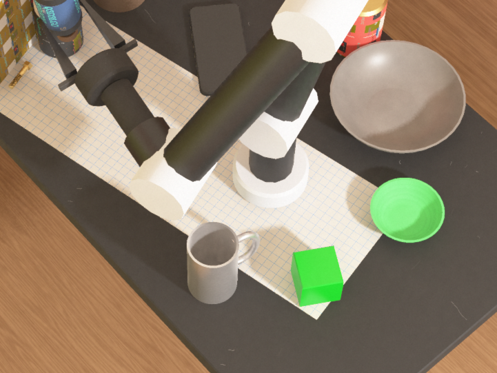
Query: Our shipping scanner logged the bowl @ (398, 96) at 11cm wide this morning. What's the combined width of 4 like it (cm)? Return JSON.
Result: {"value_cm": 44}
